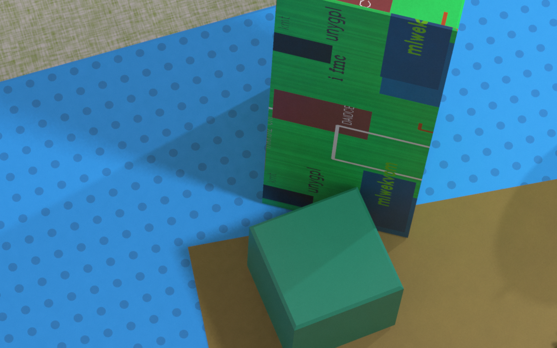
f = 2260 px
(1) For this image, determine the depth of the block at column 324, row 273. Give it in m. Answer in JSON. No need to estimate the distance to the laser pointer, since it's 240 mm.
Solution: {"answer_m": 0.993}
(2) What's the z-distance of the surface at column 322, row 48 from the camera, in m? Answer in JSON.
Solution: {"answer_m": 0.895}
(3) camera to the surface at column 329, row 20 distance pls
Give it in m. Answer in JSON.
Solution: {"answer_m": 0.871}
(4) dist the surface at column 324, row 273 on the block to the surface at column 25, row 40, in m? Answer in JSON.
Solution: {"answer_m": 0.933}
